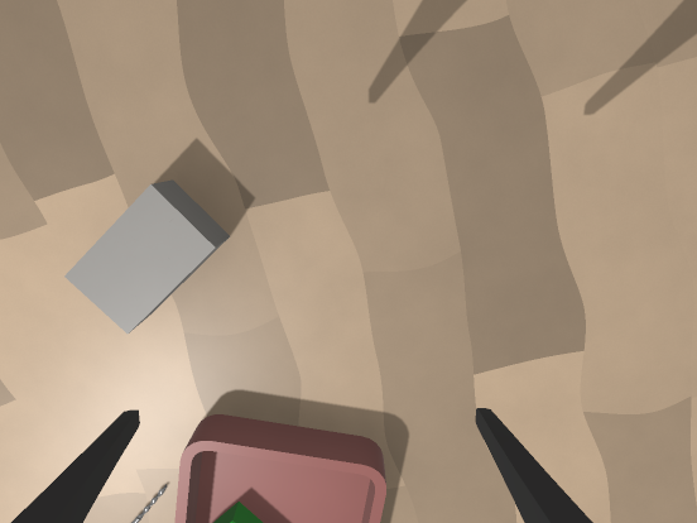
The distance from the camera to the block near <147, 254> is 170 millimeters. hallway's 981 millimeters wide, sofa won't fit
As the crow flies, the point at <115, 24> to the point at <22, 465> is 207 millimeters.
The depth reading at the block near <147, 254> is 170 millimeters.
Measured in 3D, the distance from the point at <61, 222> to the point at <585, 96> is 217 millimeters.
